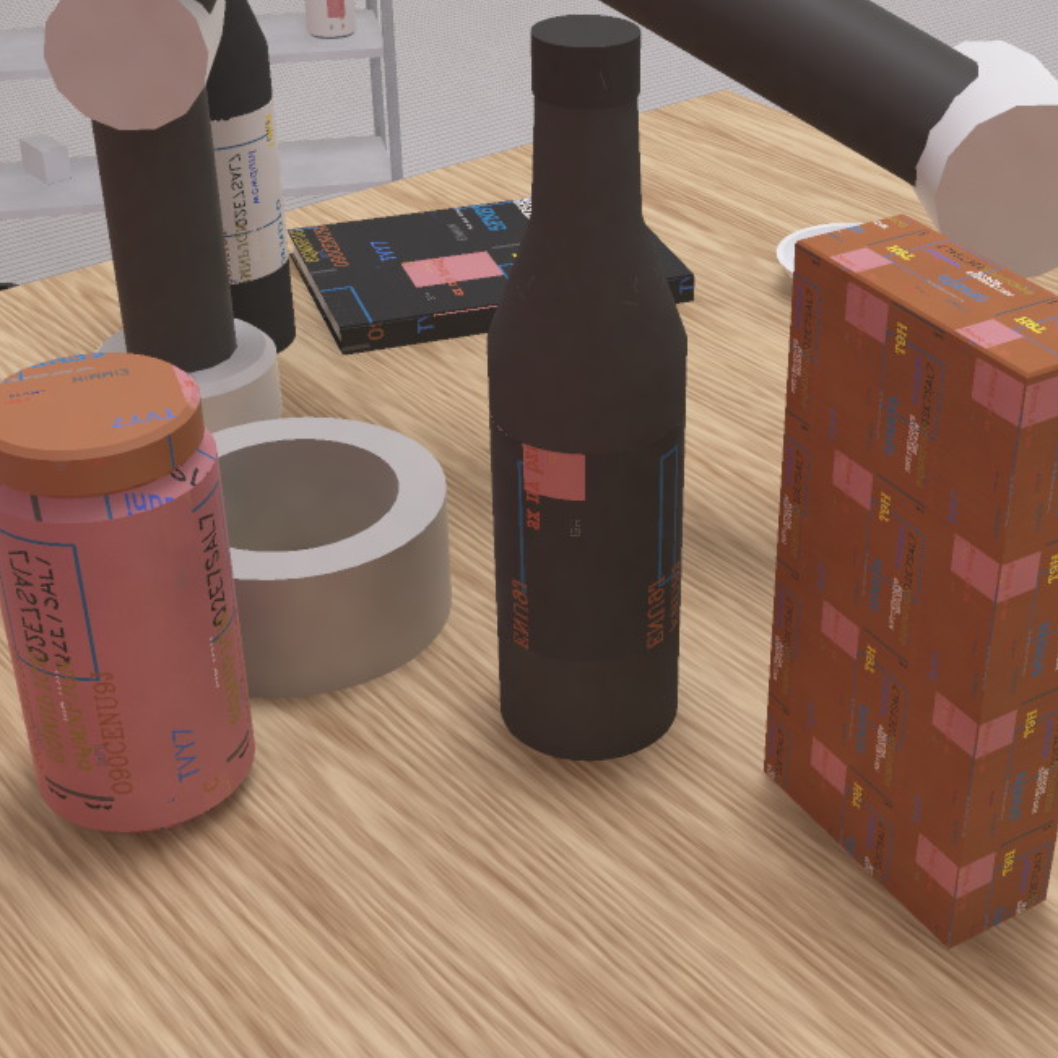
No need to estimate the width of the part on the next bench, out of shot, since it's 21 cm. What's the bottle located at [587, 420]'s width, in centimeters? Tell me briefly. Around 5.8 cm across.
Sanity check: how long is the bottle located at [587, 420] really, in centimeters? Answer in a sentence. It comes to about 23.4 cm.
